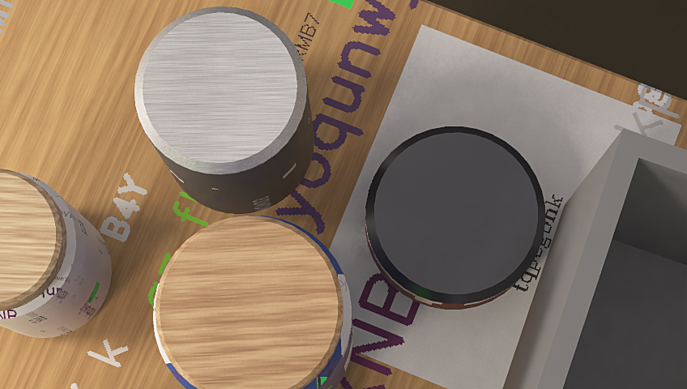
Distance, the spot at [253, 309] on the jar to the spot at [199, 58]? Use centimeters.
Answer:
11.8 cm
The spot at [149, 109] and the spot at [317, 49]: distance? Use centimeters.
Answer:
14.1 cm
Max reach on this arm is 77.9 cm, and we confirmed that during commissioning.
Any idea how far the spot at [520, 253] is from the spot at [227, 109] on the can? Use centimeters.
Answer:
15.9 cm
